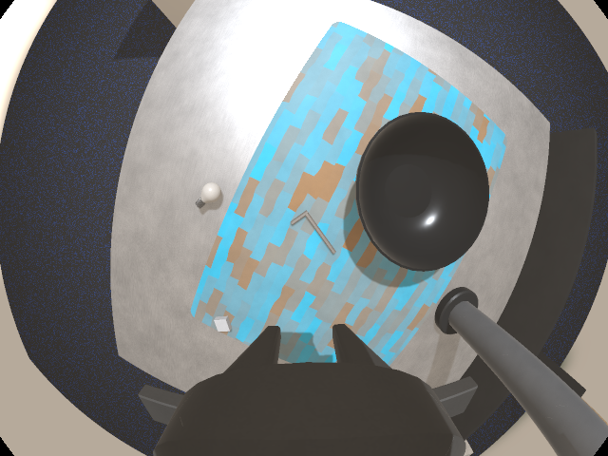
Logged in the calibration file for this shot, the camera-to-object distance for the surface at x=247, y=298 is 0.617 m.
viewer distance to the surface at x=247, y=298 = 0.617 m
